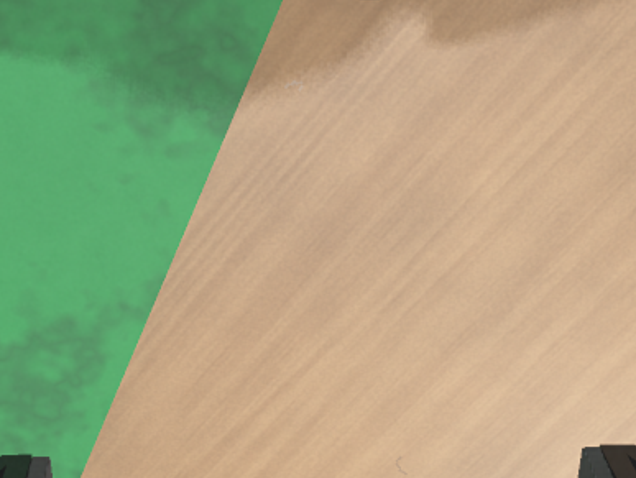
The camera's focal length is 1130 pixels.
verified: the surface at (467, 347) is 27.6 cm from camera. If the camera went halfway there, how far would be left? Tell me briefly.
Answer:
Going by the figure you gave, it's 13.8 cm.
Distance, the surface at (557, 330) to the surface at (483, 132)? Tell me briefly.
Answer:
As the crow flies, the surface at (557, 330) to the surface at (483, 132) is 5.7 cm.
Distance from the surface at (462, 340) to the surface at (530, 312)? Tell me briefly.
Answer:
Straight-line distance, the surface at (530, 312) to the surface at (462, 340): 1.7 cm.
